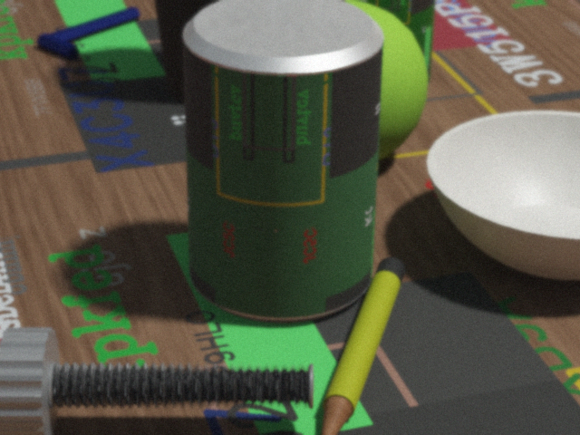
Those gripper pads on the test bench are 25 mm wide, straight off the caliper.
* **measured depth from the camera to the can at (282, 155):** 490 mm
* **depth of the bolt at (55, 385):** 454 mm
